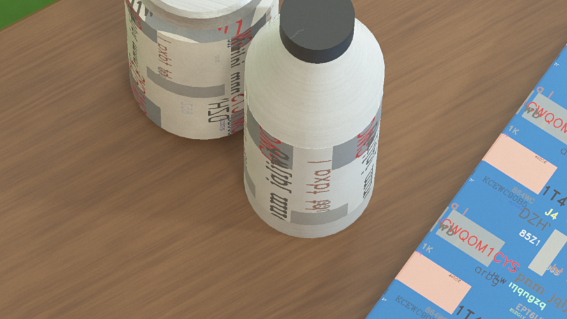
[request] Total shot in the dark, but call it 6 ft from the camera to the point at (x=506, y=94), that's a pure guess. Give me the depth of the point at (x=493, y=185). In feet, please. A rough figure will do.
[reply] Depth: 5 ft.
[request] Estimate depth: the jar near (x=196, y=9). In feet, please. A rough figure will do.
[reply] Estimated at 5 ft.
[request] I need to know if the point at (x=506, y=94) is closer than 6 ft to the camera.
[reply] yes
